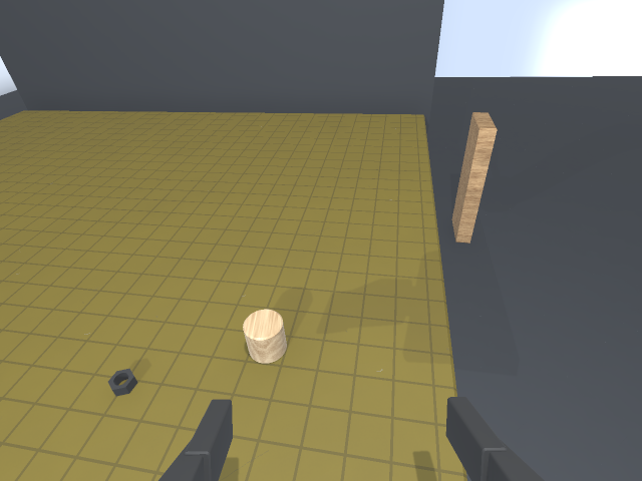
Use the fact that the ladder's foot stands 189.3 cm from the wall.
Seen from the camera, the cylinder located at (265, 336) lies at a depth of 21.8 cm.
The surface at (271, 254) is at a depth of 31.8 cm.
